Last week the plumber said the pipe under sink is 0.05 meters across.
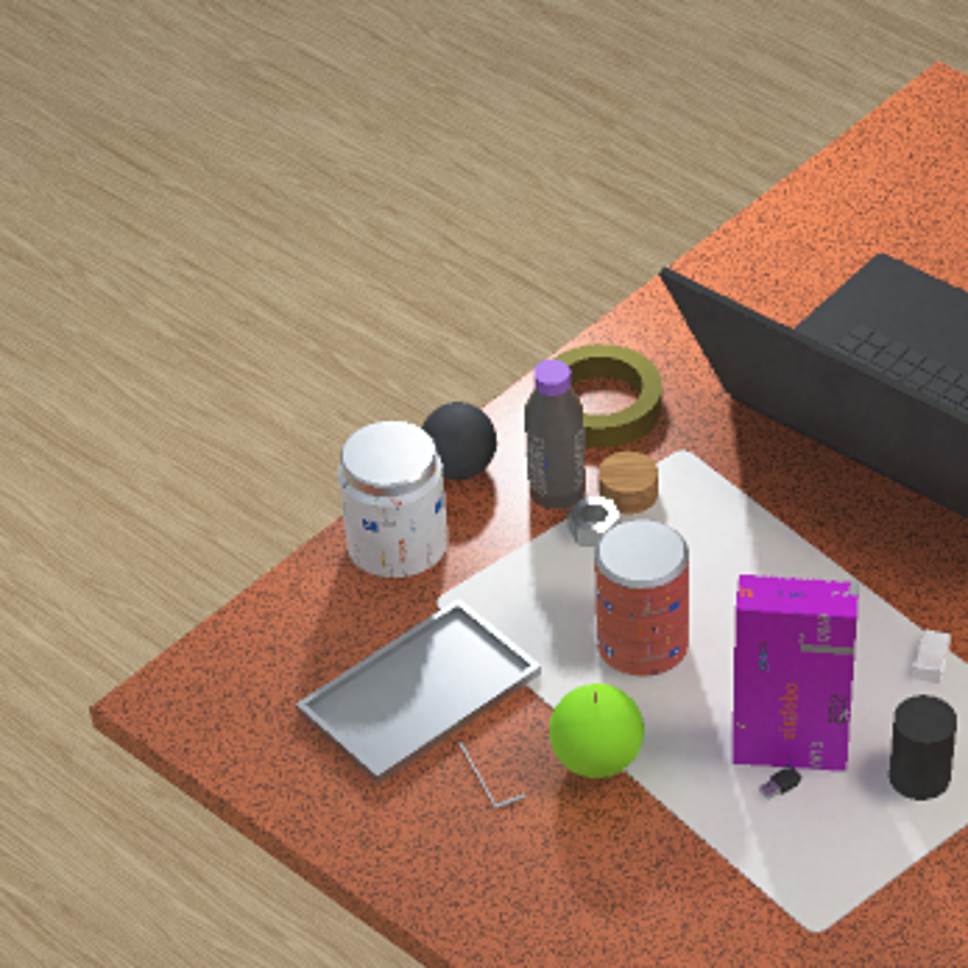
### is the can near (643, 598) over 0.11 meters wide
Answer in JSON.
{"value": false}

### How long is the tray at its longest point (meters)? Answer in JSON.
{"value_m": 0.17}

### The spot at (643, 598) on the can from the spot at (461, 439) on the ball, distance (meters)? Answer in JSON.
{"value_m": 0.27}

